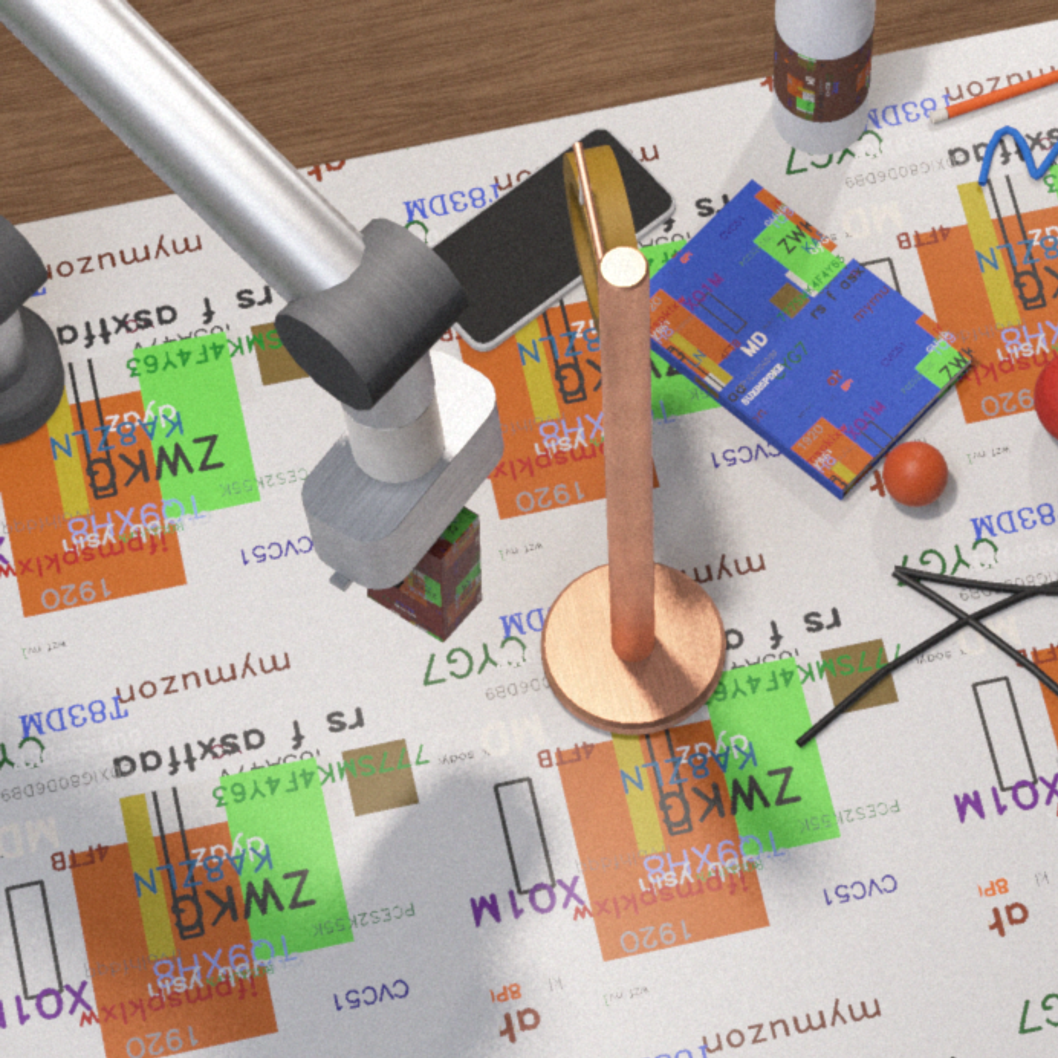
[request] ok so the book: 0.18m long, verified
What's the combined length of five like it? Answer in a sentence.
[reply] That would be 0.9m.
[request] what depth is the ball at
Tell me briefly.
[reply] Depth: 2.8m.
